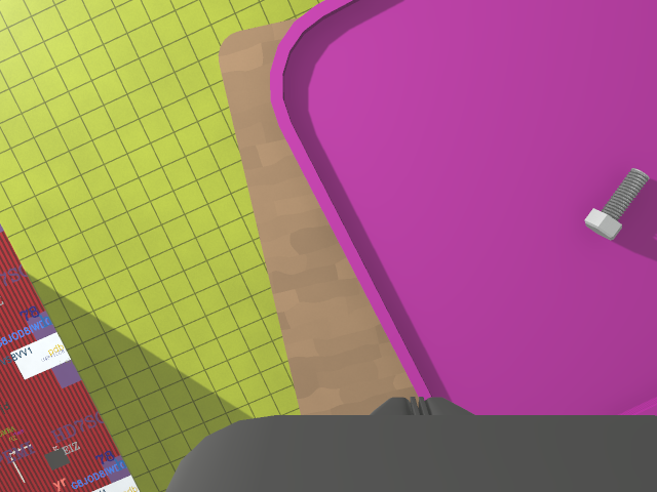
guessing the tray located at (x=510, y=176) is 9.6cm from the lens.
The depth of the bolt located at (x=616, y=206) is 29.6cm.
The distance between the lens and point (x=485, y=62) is 29.8cm.
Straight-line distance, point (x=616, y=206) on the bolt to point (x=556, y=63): 7.7cm.
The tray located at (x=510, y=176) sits 30.6cm from the camera.
